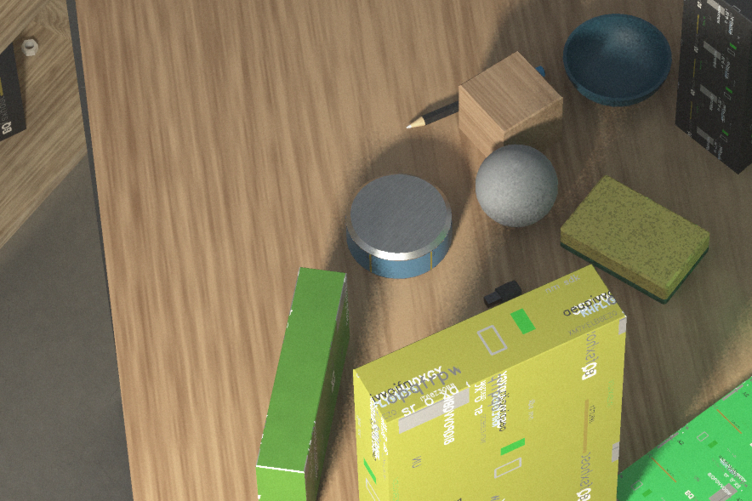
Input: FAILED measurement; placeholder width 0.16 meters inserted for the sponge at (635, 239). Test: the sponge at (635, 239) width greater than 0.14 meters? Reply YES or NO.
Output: NO
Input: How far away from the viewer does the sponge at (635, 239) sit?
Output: 3.12 meters
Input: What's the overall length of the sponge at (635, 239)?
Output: 0.11 meters
